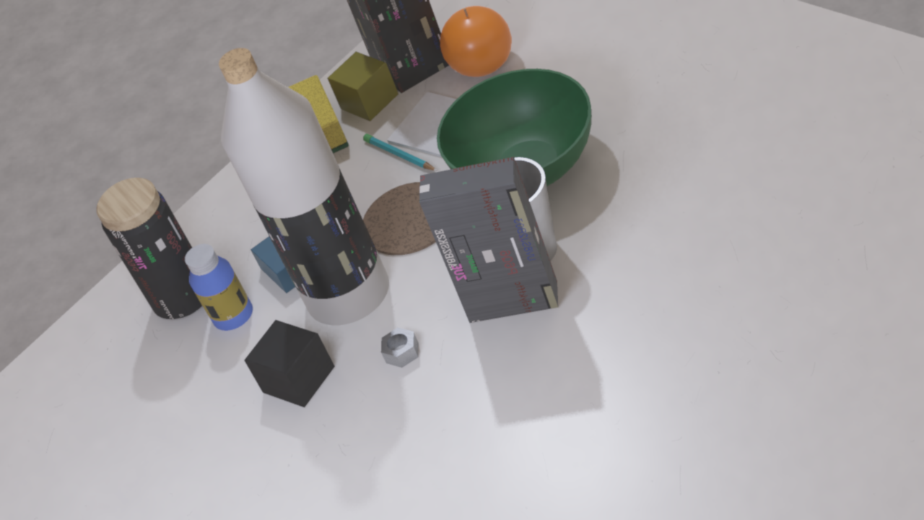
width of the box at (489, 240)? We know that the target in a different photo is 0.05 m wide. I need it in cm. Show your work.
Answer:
Distance ≈ 151.5 cm
Opposite edges: (443, 257), (537, 224)
Span in the image = √((537 - 443)² + (257 - 224)²) = 100 px
Focal length ≈ 1660 px
Physical span = distance × span in the image / focal length = 151.5 × 100 / 1660 = 9.1 cm
